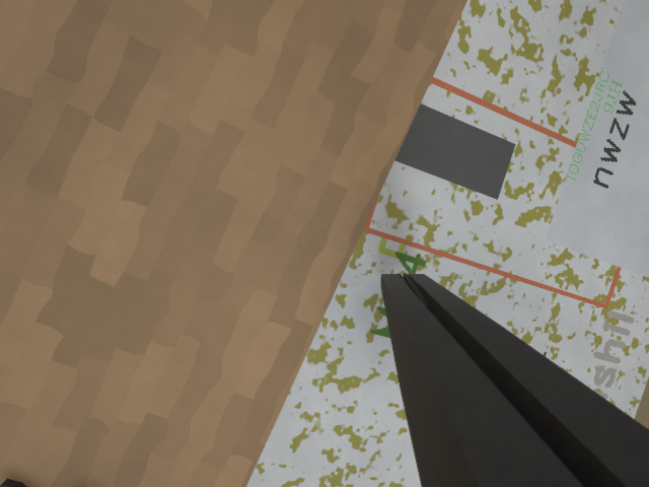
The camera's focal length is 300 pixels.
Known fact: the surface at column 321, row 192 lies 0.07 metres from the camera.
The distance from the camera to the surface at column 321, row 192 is 0.07 metres.
